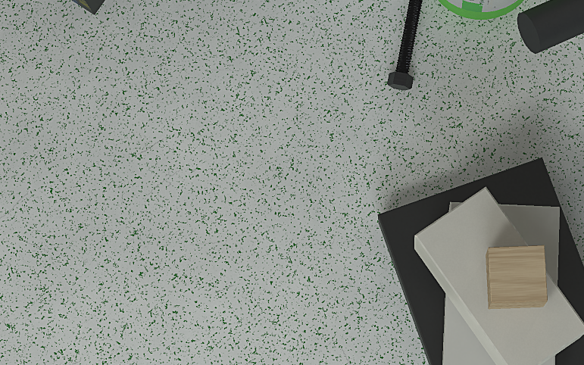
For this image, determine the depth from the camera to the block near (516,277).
76 cm
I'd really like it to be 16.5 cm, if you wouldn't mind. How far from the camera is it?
76 cm
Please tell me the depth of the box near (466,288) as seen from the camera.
78.8 cm
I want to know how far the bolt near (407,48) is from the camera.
91.1 cm
